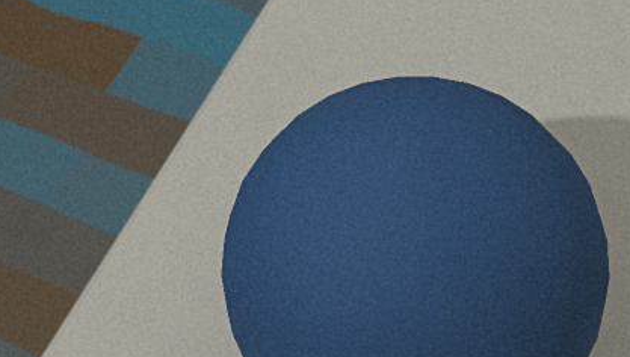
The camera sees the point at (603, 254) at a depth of 10.8 inches.
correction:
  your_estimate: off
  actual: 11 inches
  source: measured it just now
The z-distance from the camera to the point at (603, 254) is 11 inches.
